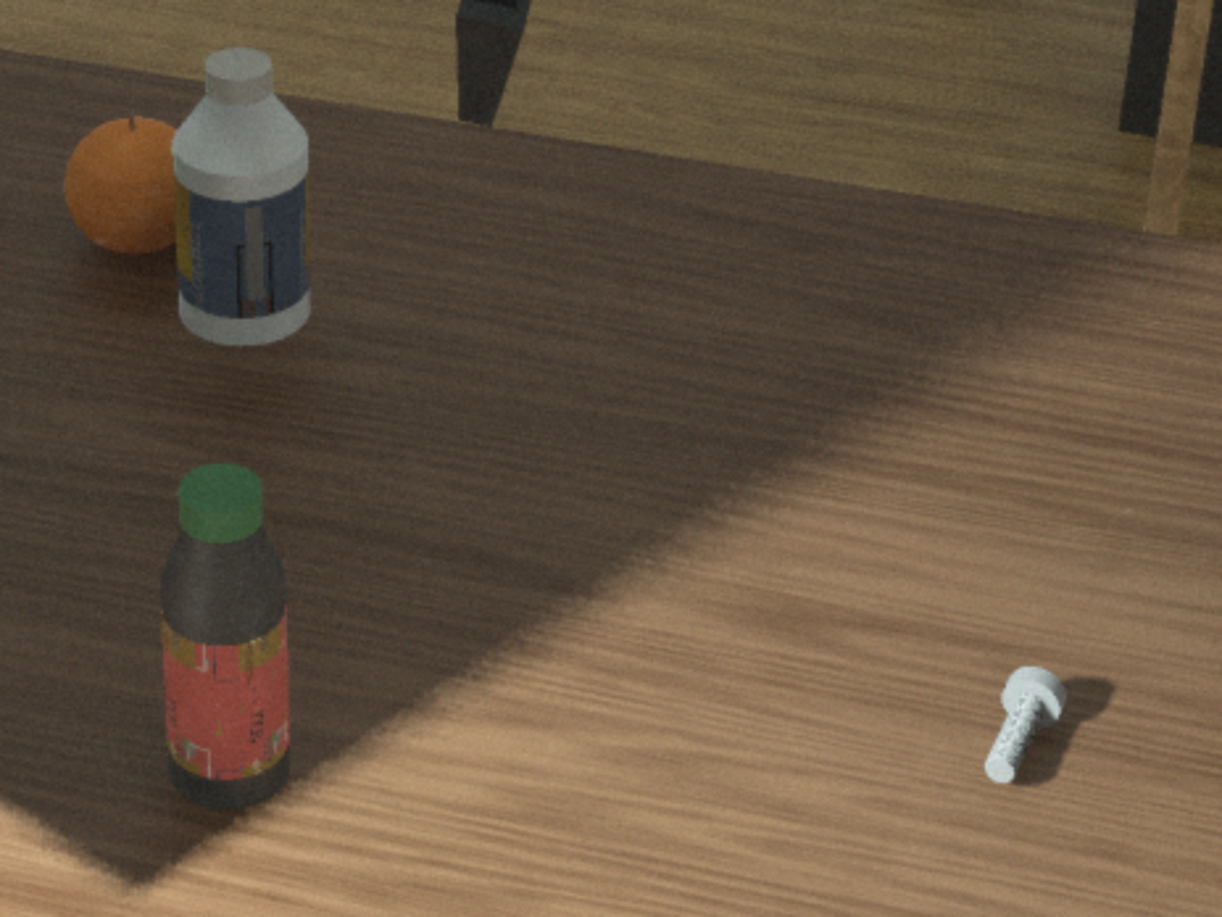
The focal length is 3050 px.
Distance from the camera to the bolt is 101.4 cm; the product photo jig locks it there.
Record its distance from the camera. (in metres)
1.014 metres.
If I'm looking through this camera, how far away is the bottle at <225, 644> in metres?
0.957 metres.
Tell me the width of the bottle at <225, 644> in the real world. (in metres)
0.038 metres.
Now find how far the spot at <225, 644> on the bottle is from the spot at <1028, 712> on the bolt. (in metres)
0.271 metres.
